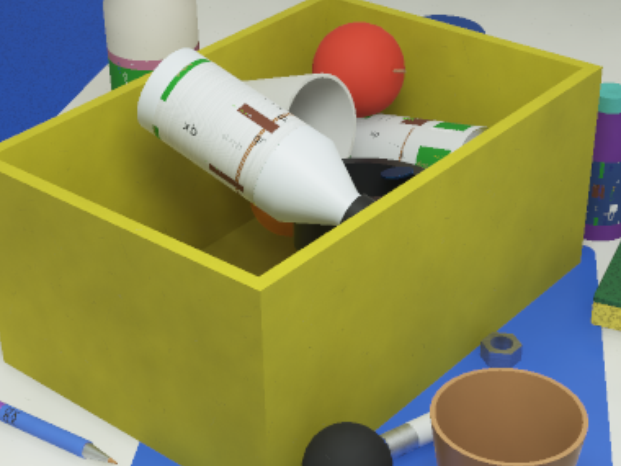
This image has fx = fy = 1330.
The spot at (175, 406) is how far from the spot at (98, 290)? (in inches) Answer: 4
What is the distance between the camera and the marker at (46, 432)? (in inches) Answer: 35
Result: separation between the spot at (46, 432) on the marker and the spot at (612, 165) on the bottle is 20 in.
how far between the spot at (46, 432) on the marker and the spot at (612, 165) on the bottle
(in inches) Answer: 20
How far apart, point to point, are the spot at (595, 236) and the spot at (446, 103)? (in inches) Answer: 7
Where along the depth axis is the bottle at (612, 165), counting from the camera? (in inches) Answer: 43
